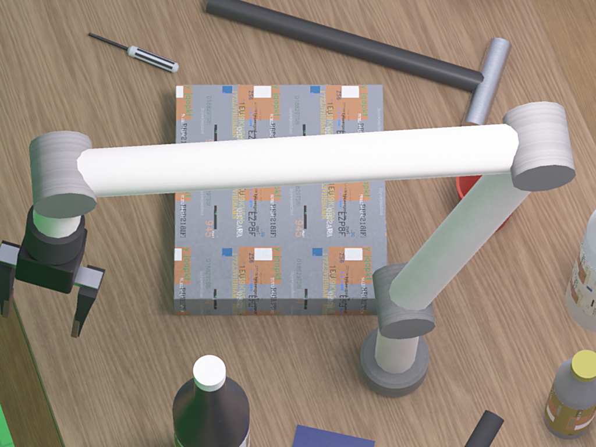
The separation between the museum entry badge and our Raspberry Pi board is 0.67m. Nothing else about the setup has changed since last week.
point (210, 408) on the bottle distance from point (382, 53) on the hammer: 0.56m
